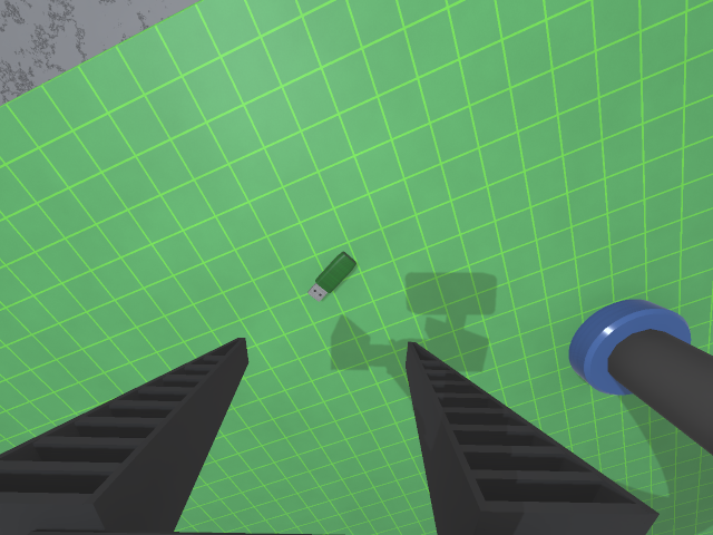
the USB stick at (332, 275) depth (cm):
20.4
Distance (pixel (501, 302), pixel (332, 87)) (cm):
21.1
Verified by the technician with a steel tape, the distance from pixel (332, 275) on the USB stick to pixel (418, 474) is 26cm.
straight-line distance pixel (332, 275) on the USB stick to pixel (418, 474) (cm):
26
